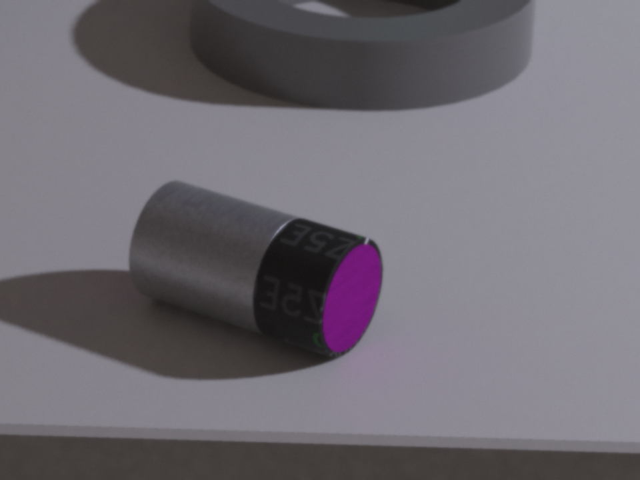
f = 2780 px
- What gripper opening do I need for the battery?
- Approx. 32 mm.
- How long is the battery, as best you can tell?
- Approx. 68 mm.
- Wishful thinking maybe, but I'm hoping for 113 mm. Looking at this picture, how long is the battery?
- Approx. 68 mm.
